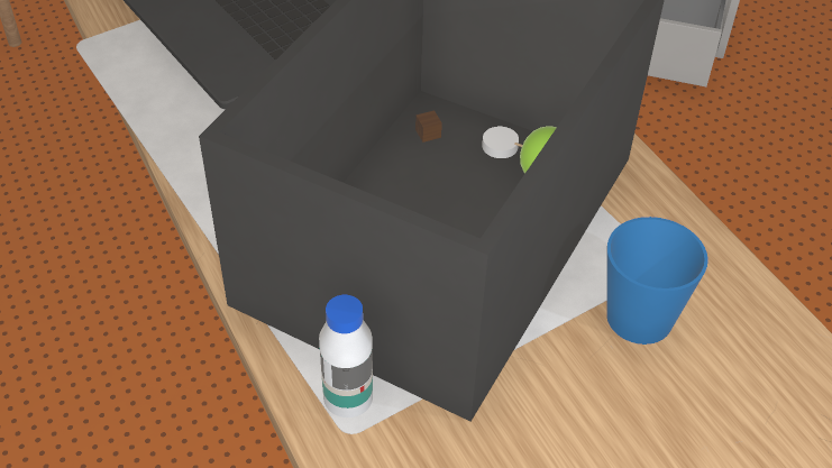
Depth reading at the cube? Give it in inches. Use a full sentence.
In camera coordinates, the cube has a depth of 46.1 inches.
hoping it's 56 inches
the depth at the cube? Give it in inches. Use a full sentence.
The z-distance from the camera to the cube is 46.1 inches.
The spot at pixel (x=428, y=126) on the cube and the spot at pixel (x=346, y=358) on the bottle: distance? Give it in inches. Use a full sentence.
The Euclidean distance from the spot at pixel (x=428, y=126) on the cube to the spot at pixel (x=346, y=358) on the bottle measures 14.5 inches.
